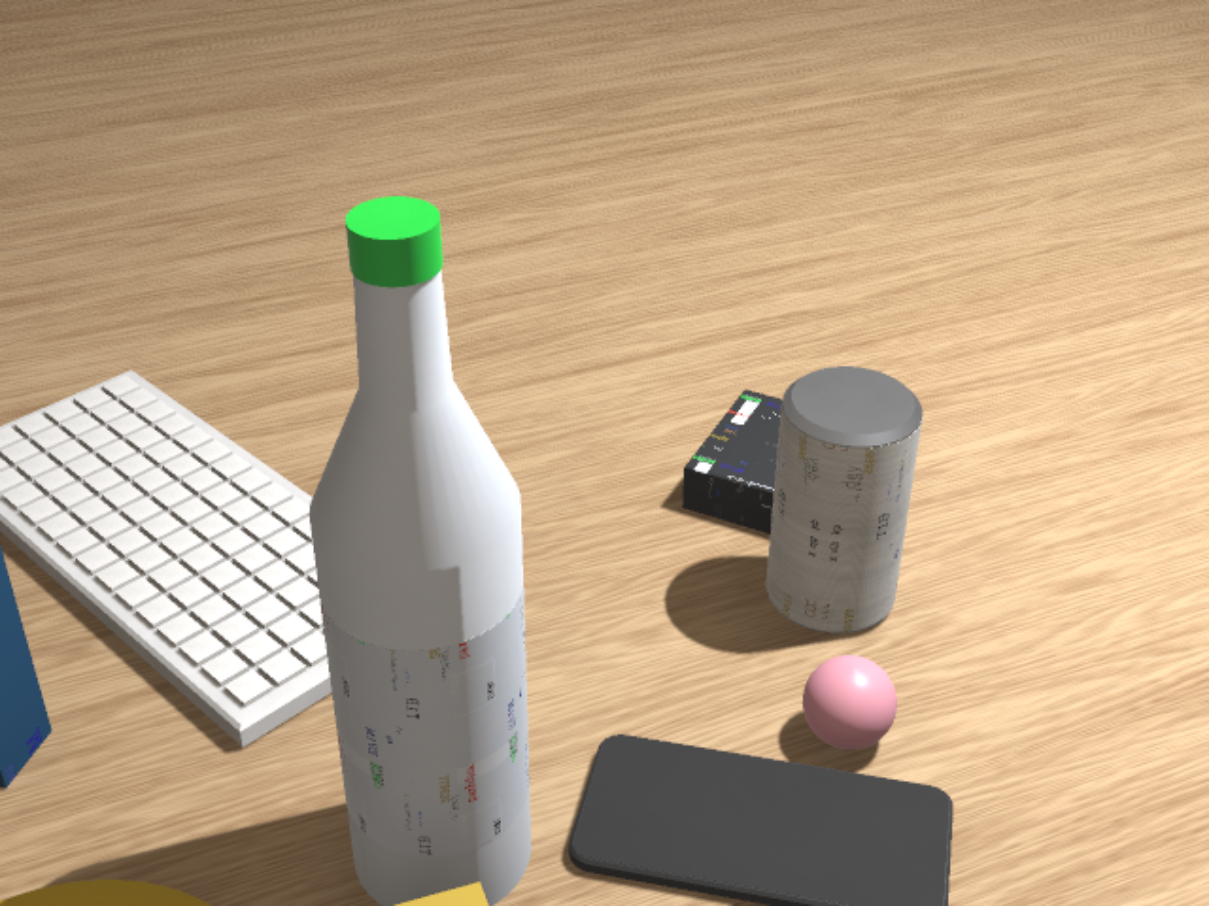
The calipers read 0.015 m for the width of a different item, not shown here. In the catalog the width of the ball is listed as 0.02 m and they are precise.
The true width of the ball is 0.02 m.
